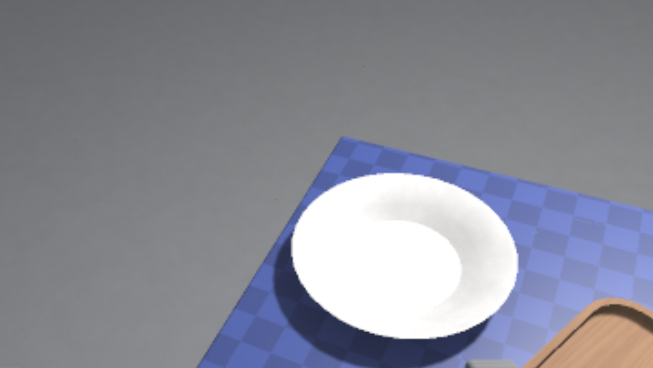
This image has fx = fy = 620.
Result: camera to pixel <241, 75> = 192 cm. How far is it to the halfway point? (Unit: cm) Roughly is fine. 96 cm
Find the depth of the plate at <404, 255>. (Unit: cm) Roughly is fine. roughly 37 cm
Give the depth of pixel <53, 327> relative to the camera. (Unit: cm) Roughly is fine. roughly 123 cm
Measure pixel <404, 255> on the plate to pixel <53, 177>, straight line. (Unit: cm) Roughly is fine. roughly 142 cm
